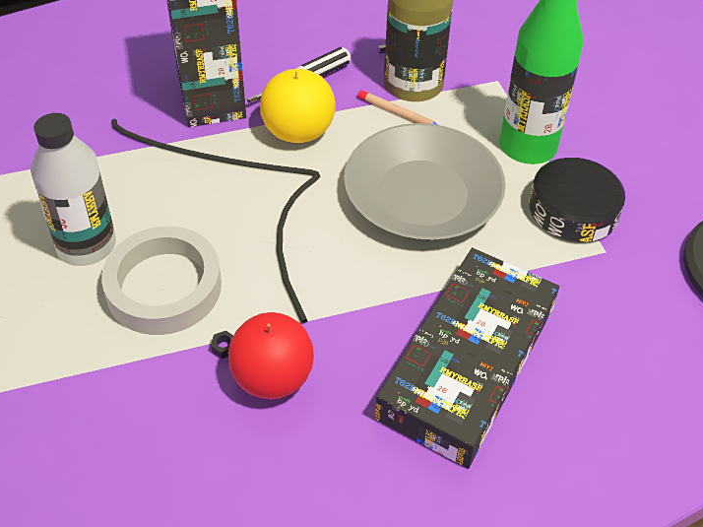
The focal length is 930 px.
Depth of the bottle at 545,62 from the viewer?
33.5 inches.

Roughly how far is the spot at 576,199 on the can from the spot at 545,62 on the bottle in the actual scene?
5.1 inches.

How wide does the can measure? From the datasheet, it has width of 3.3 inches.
3.3 inches.

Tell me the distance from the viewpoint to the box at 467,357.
29.6 inches.

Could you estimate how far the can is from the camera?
34.4 inches.

